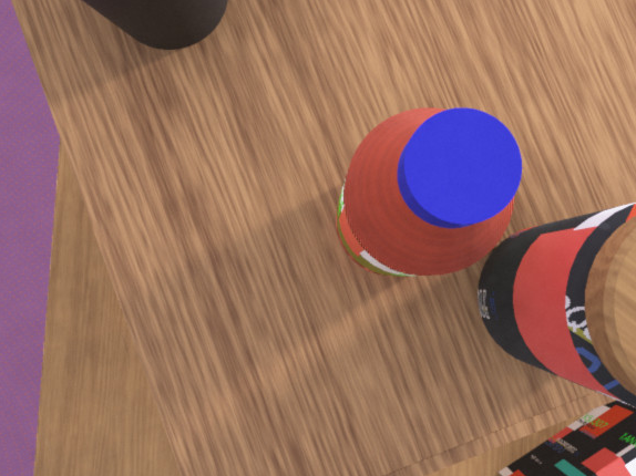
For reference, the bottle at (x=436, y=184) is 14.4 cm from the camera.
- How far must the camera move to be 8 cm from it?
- 6.4 cm
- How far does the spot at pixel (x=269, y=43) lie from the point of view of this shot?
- 28.7 cm
